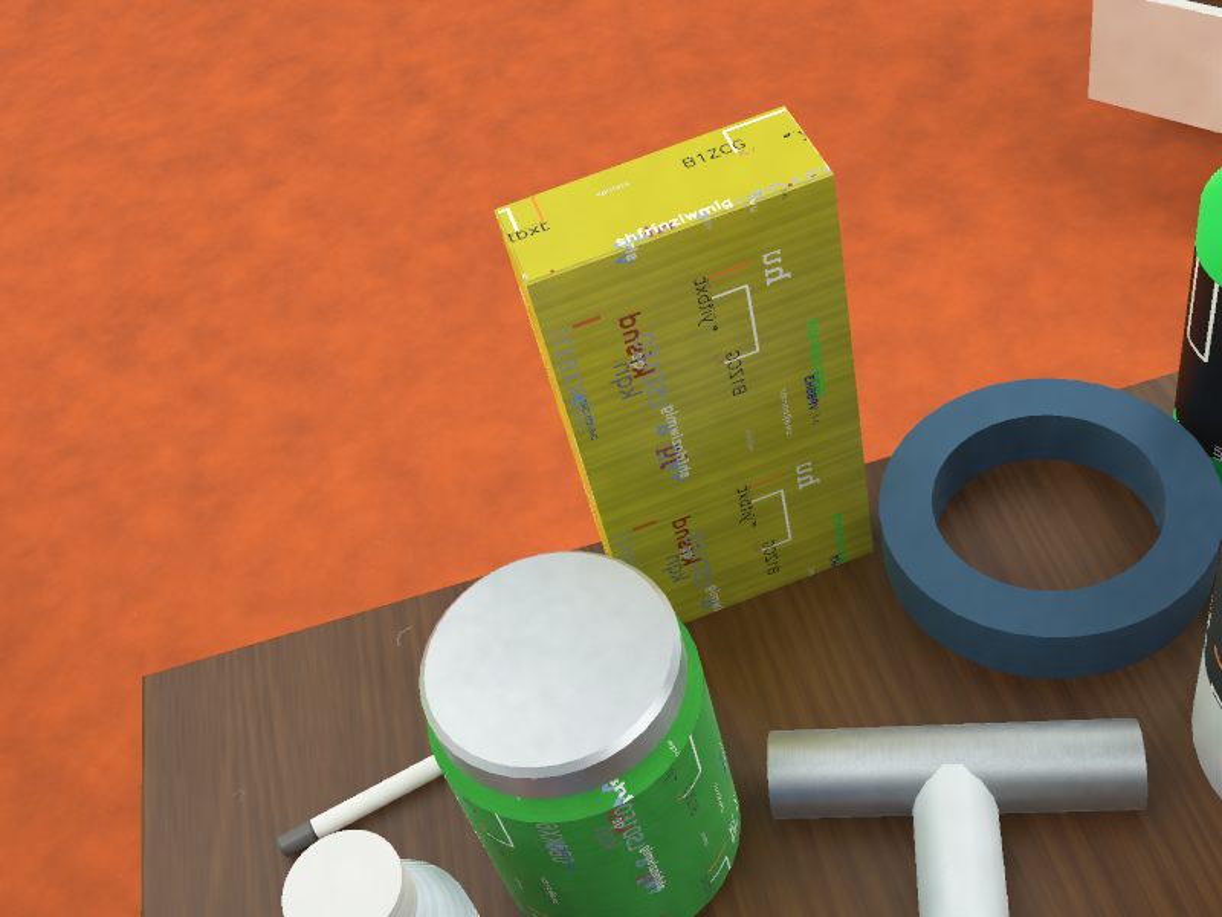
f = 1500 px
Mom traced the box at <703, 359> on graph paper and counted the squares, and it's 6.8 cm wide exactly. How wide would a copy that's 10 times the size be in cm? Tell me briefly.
It works out to 68 cm.
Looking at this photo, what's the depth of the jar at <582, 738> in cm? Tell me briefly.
The camera is separated from the jar at <582, 738> by 28.5 cm.
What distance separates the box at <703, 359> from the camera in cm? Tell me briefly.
The camera sees the box at <703, 359> at a depth of 32.9 cm.
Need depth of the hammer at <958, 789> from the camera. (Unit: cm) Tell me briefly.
The hammer at <958, 789> is at a depth of 32.8 cm.
